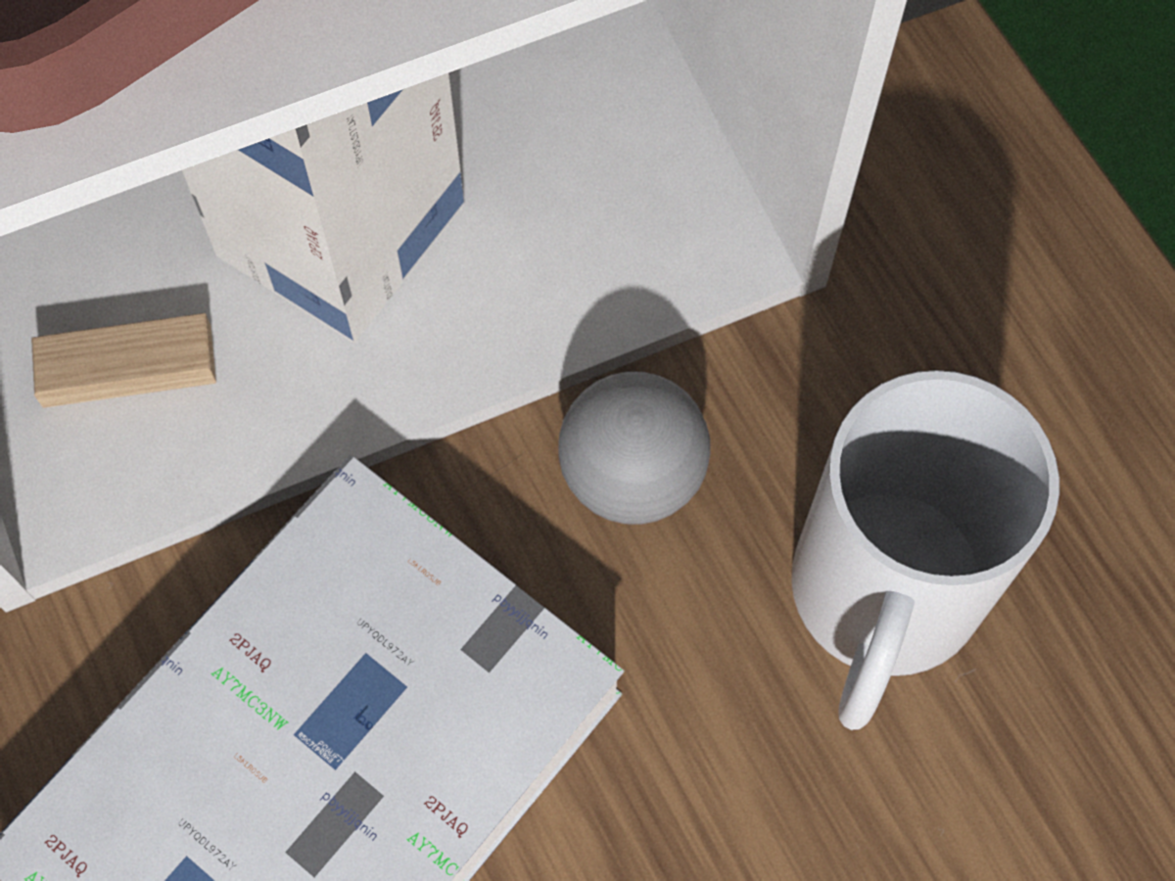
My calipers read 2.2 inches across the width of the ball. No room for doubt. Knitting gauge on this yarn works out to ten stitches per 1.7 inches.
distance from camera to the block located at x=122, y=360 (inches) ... 27.9
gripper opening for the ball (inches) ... 2.2
